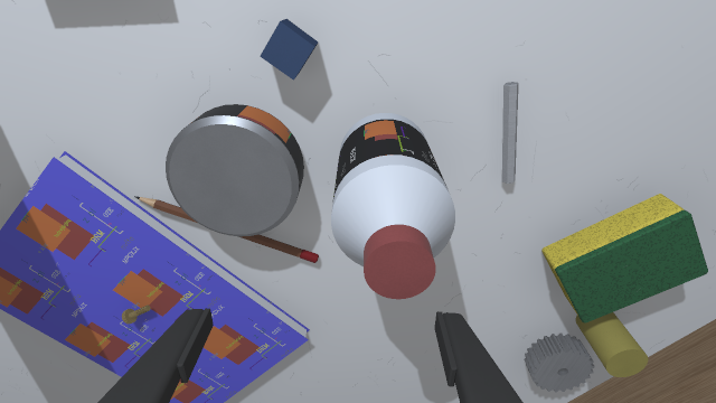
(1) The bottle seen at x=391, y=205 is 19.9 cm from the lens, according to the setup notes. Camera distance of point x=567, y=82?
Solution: 28.8 cm
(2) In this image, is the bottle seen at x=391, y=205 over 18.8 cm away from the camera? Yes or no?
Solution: yes
